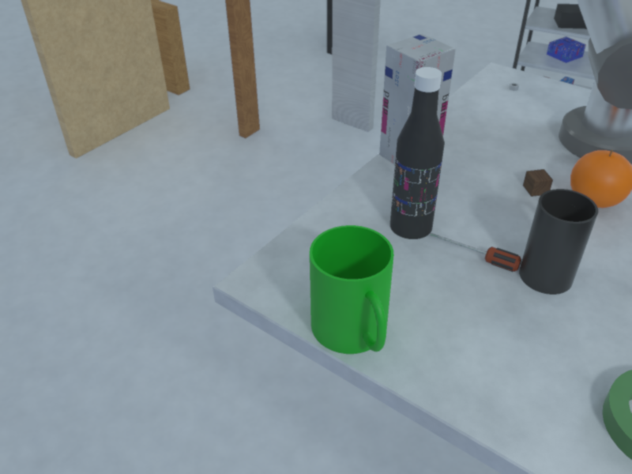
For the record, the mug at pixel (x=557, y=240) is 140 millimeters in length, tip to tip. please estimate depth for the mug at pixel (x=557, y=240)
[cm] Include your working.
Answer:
True span ≈ 14.0 cm (your figure)
Endpoints: (540, 291), (573, 190)
Apparent span = sqrt((573 - 540)^2 + (291 - 190)^2) = 106 px
Focal length ≈ 620 px
Depth = focal length * true span / apparent span = 620 * 14.0 / 106 = 81.9 cm
